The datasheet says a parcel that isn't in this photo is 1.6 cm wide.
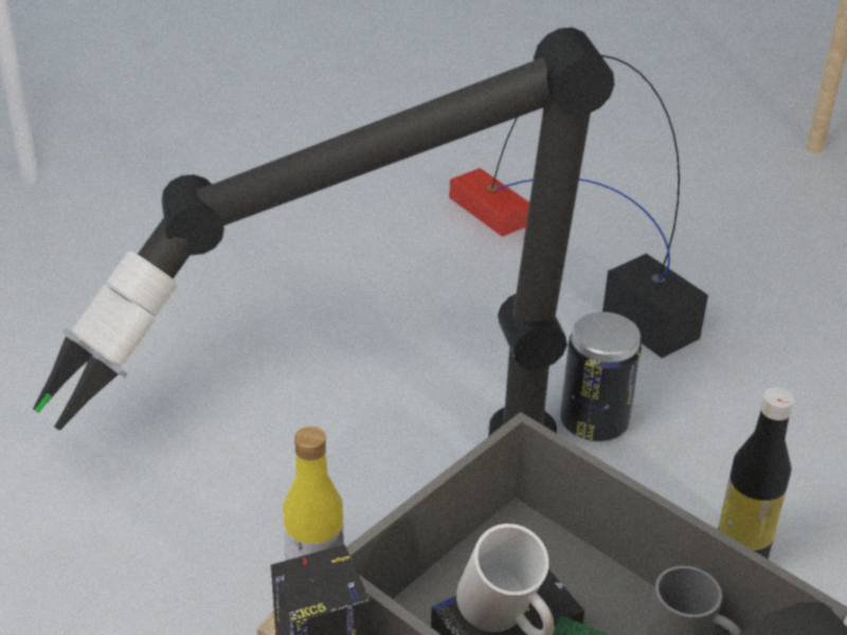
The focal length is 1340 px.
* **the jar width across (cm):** 8
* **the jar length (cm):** 15
